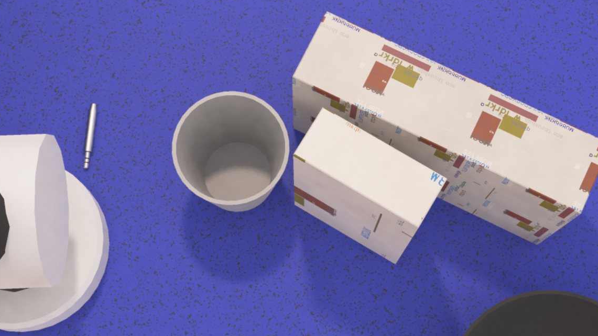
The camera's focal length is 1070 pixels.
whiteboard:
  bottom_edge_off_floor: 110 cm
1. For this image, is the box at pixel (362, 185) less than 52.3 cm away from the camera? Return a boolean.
False
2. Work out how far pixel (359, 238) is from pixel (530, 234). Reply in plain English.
Going straight from pixel (359, 238) to pixel (530, 234) covers 13.7 cm.
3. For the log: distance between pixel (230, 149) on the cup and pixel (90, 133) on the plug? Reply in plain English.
Going straight from pixel (230, 149) on the cup to pixel (90, 133) on the plug covers 11.7 cm.
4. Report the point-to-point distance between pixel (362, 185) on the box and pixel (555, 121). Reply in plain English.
The straight-line distance between pixel (362, 185) on the box and pixel (555, 121) is 15.2 cm.
